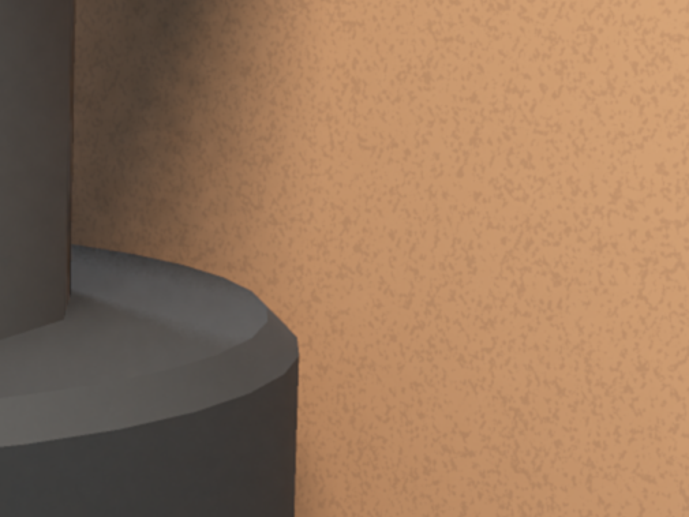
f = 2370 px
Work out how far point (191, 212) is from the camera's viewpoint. 338 mm
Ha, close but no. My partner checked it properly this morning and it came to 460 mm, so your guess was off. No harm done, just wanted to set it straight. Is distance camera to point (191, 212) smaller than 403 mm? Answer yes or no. no
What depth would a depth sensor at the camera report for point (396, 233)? 419 mm
